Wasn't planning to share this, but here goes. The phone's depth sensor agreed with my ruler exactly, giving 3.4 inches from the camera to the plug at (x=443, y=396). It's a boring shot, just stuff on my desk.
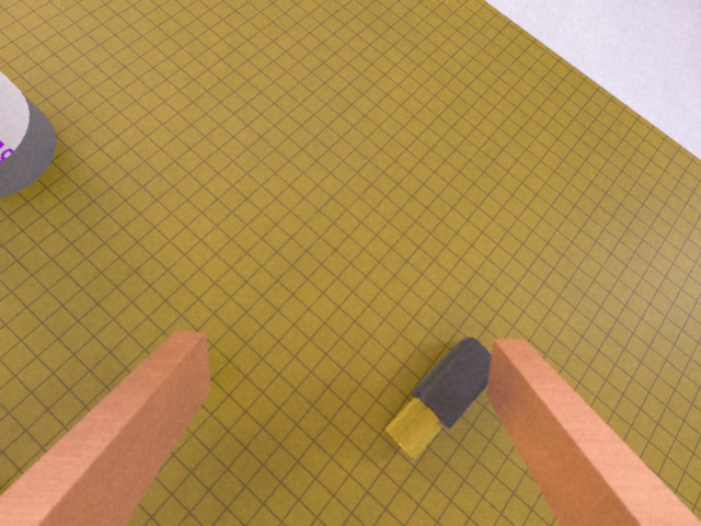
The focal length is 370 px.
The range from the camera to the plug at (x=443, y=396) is 3.4 inches.
